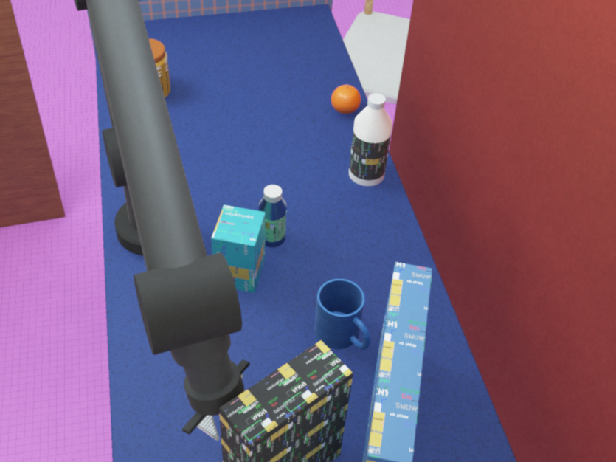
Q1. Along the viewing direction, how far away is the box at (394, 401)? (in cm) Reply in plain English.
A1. Seen from the camera, the box at (394, 401) lies at a depth of 98.5 cm.

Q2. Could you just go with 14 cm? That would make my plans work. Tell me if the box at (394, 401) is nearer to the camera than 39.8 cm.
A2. no

